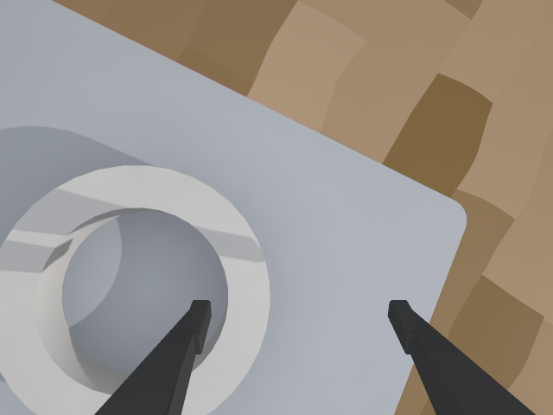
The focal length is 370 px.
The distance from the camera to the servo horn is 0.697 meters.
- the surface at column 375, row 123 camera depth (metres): 0.196
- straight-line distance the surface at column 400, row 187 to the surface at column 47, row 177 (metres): 0.175
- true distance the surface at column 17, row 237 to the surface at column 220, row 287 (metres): 0.087
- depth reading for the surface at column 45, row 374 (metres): 0.144
